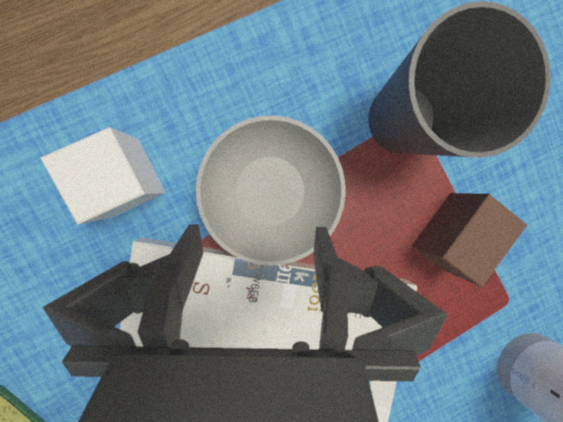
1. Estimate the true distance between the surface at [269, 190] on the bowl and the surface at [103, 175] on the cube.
11.9cm.
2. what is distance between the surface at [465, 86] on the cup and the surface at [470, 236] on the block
11.1cm.
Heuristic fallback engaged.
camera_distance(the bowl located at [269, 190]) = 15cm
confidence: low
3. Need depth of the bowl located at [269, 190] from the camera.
23.9cm.
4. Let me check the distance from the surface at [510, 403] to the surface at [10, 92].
124.9cm.
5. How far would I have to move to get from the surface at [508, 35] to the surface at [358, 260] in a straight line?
18.3cm.
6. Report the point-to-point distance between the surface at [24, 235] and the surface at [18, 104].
86.8cm.
